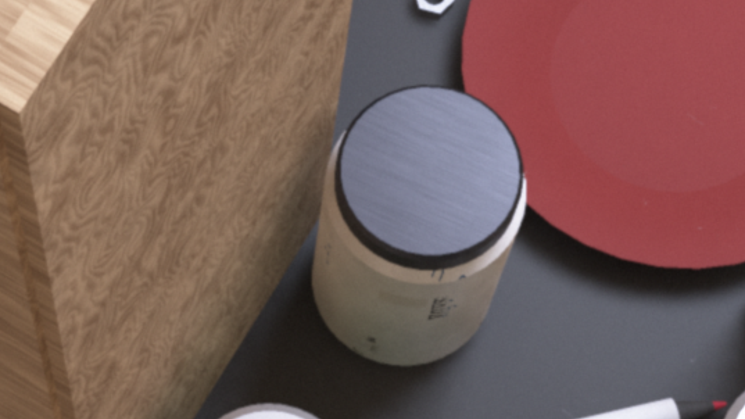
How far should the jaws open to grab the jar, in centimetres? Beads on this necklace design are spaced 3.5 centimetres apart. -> 7.6
